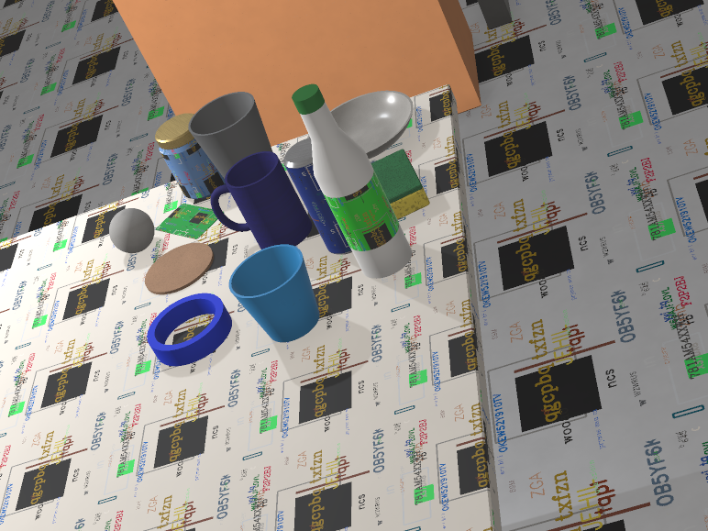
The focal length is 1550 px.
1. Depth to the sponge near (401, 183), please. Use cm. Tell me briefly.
Around 178 cm.
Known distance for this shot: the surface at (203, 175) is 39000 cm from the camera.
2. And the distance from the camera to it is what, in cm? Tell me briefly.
39000 cm can't be right. It looks like about 197 cm.
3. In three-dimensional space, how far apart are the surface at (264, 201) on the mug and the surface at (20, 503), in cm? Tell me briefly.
43 cm or so.
